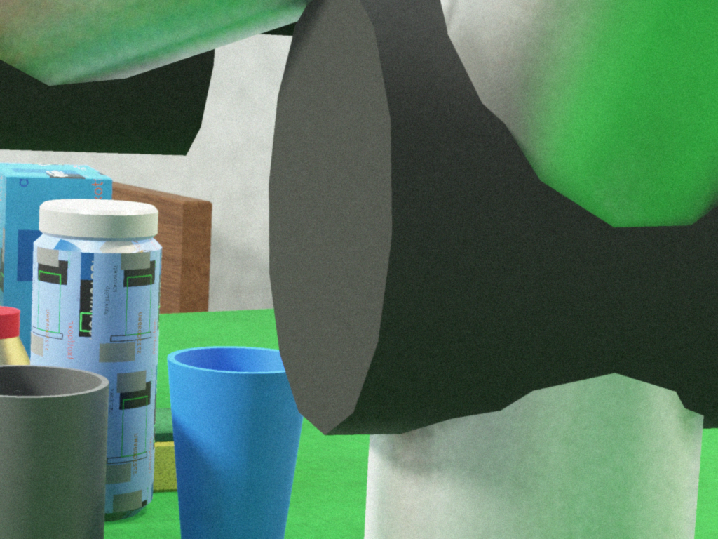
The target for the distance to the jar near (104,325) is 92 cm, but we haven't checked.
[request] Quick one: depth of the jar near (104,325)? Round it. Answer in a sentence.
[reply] Seen from the camera, the jar near (104,325) lies at a depth of 80 cm.
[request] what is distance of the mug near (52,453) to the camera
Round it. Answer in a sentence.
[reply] The mug near (52,453) has a depth from the camera of 72 cm.
